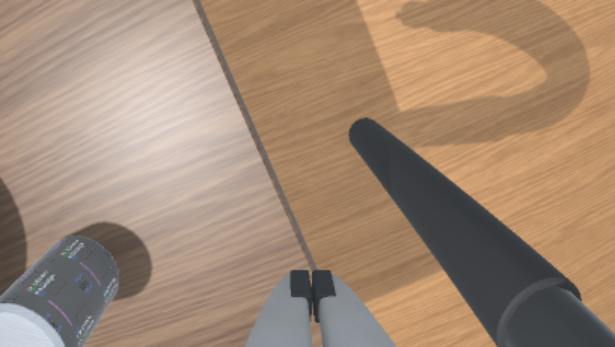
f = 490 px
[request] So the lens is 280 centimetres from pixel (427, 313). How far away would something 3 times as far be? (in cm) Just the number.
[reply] 840
